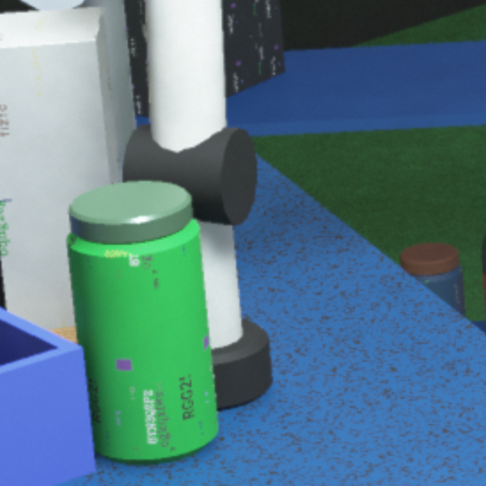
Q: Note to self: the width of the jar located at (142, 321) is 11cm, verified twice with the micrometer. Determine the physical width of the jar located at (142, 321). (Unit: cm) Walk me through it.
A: Actual span = 11.0 cm (your figure)
No estimate is needed, so the answer is 11.0 cm.
